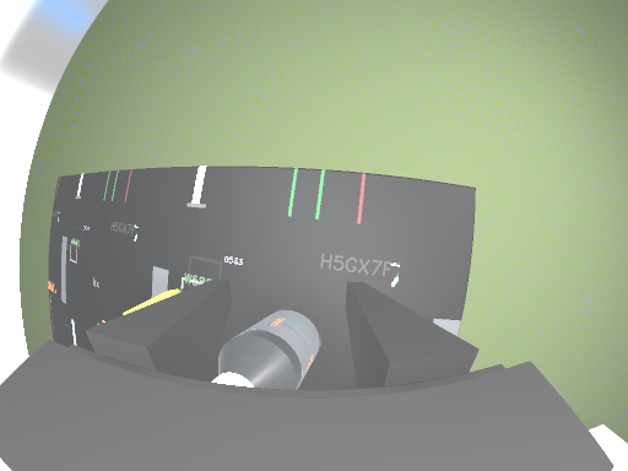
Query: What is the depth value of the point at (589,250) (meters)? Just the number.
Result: 0.744
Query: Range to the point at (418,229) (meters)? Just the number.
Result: 0.231
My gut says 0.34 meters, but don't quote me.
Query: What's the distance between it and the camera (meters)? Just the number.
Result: 0.231
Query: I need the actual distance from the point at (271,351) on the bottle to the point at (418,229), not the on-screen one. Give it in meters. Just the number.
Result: 0.17
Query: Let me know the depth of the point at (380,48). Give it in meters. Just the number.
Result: 1.027
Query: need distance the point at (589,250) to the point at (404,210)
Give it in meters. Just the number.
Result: 1.389
